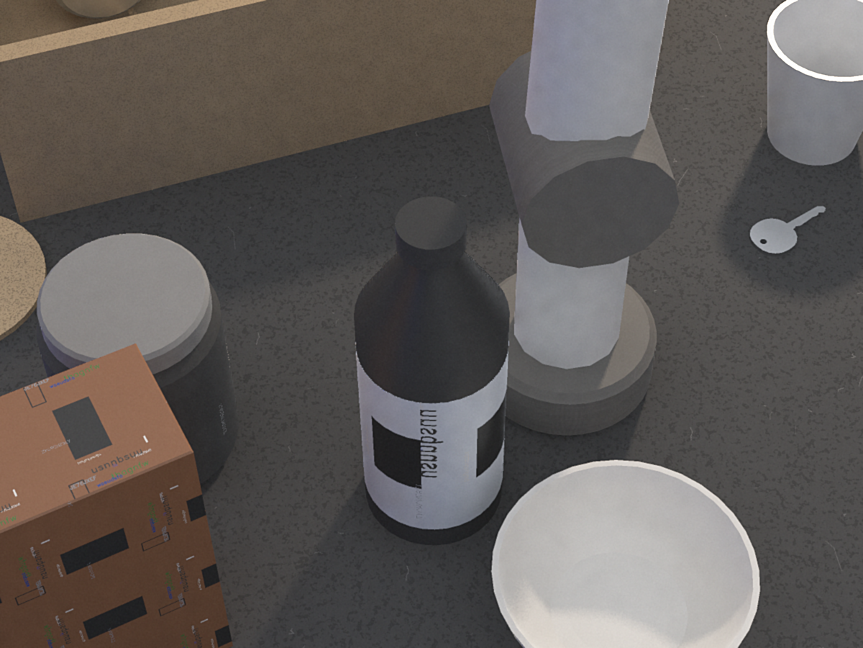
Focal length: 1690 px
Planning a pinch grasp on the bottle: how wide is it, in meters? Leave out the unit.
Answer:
0.067
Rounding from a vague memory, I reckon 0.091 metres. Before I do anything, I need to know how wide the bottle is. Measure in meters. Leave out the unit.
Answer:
0.067
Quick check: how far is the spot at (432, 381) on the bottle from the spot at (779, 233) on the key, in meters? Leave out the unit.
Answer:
0.313
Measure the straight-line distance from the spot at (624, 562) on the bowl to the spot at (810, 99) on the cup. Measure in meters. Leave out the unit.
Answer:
0.299
